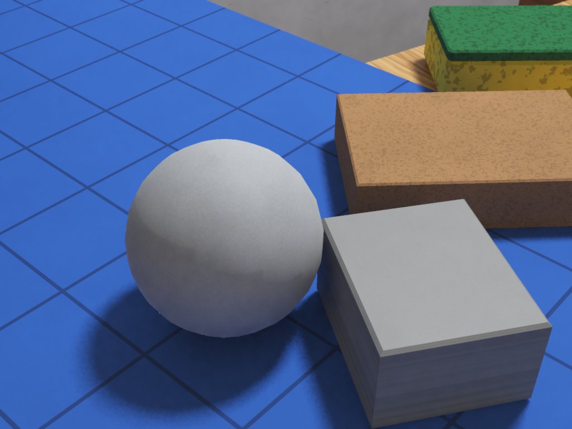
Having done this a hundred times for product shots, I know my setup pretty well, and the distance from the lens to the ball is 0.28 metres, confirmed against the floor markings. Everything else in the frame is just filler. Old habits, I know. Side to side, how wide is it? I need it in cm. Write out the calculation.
Distance from the camera ≈ 28.0 cm (as stated)
Endpoints: (150, 172), (297, 303)
Size in pixels = √((297 - 150)² + (303 - 172)²) = 197 px
Focal length ≈ 800 px
Physical size = distance from the camera × size in pixels / focal length = 28.0 × 197 / 800 = 6.9 cm
